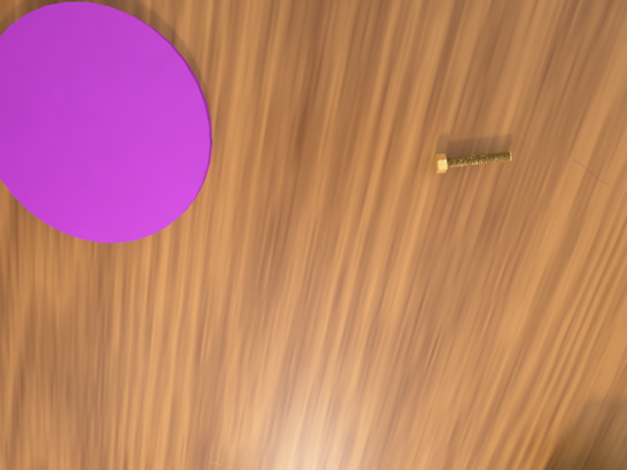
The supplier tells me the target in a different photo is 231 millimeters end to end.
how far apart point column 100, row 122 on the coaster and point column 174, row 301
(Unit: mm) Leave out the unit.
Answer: 79
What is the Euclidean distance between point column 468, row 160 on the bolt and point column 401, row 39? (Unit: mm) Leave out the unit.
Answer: 50
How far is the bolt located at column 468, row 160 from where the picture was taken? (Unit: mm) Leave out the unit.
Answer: 169
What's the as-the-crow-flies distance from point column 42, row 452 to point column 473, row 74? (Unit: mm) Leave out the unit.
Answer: 265
